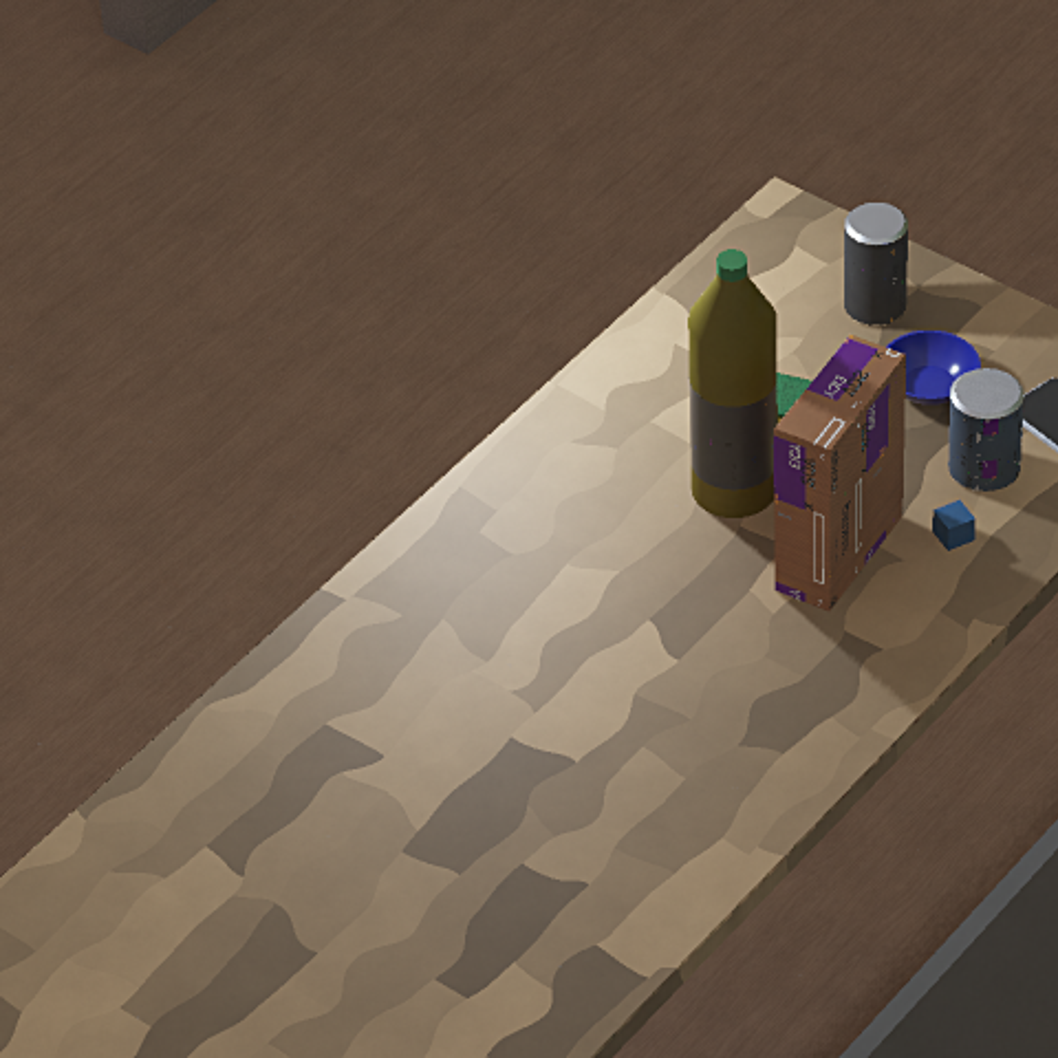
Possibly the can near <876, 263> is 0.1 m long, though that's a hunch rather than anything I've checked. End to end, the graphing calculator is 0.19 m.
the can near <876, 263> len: 0.13 m
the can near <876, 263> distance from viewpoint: 5.19 m
